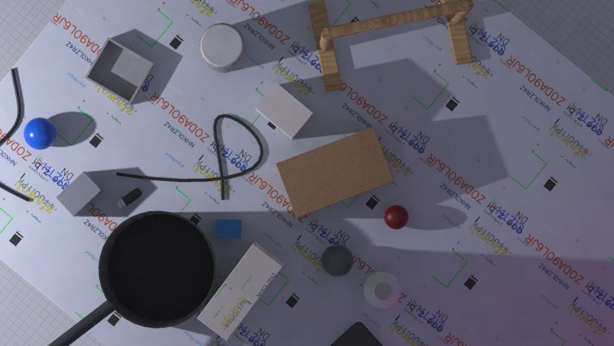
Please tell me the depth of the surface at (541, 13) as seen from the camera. 438 cm.
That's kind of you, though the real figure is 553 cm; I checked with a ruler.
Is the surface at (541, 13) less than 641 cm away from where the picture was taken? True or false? True.
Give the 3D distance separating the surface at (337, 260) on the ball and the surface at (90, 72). 68 cm.
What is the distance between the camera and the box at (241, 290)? 431 cm.
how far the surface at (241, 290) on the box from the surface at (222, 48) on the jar 53 cm.
